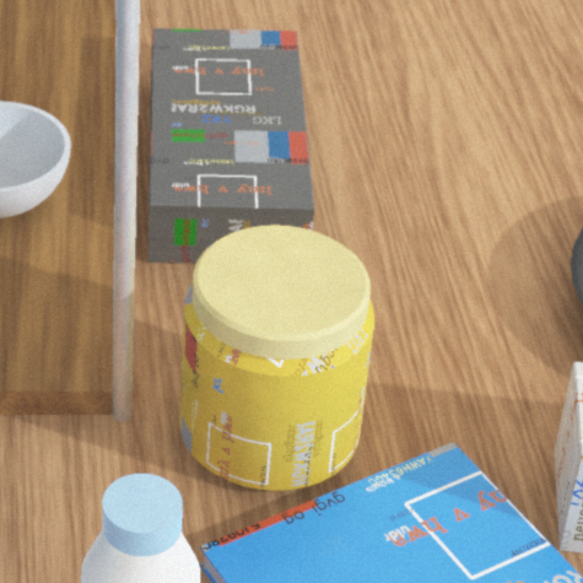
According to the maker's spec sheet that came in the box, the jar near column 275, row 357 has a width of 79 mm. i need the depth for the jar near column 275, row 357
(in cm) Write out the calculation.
True size ≈ 7.9 cm (given)
Opposite edges: (183, 352), (368, 363)
Size in the image = √((368 - 183)² + (363 - 352)²) = 185 px
Focal length ≈ 1820 px
Distance from the camera = focal length × true size / size in the image = 1820 × 7.9 / 185 = 77.7 cm
